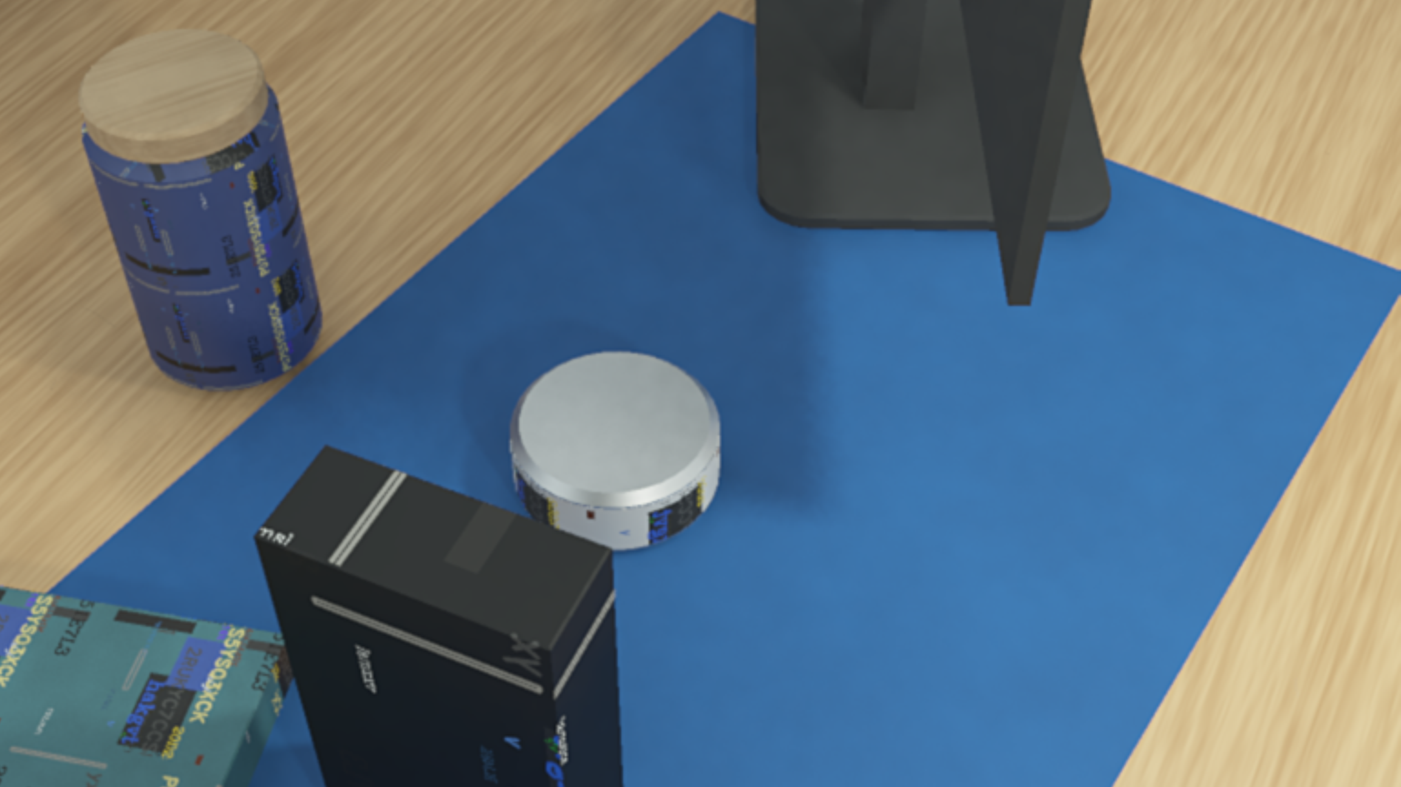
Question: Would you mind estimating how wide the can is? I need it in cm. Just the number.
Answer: 8.2

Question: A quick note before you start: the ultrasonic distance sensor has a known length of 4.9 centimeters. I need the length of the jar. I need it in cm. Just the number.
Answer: 15.5

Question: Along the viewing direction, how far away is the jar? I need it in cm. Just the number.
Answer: 67.8

